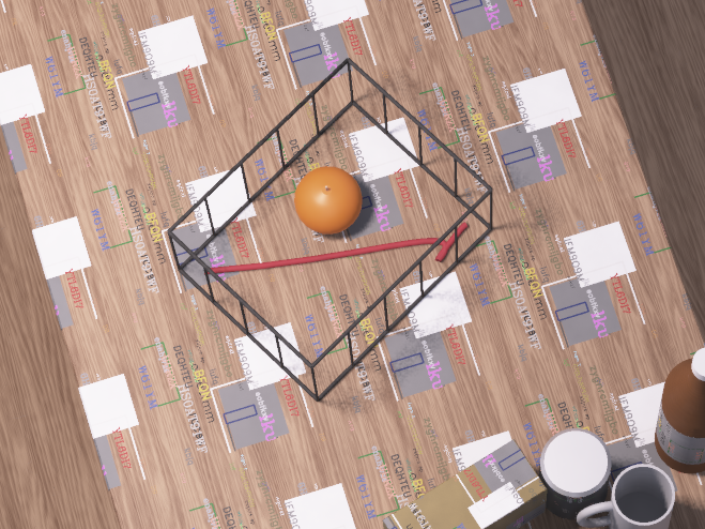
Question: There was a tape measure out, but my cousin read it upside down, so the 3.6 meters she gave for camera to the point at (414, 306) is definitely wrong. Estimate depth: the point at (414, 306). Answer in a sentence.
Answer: I'd say 3.63 meters.

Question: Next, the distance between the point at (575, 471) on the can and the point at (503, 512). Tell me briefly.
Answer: approx 0.09 meters

